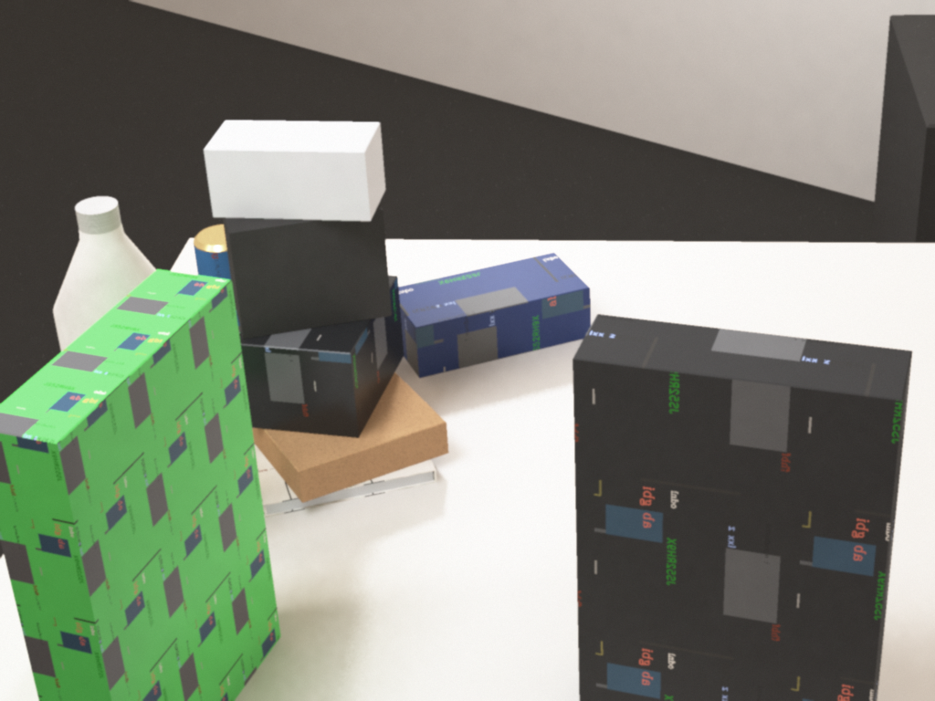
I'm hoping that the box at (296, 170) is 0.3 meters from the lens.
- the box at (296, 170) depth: 1.3 meters.
